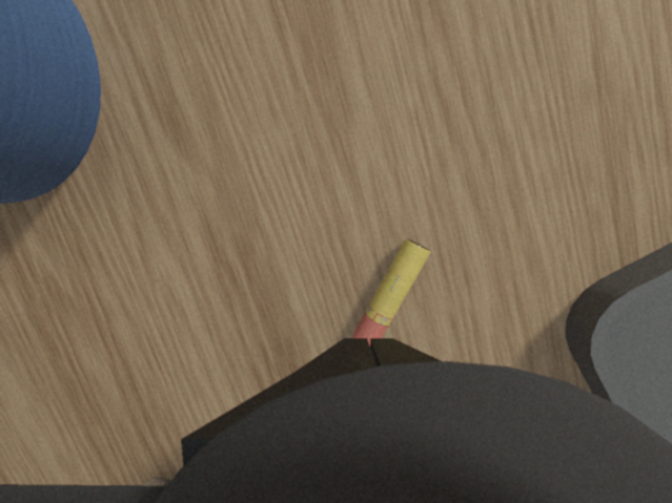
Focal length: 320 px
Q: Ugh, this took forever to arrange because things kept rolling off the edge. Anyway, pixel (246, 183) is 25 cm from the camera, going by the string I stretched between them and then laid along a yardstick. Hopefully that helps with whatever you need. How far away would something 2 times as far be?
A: 50 cm
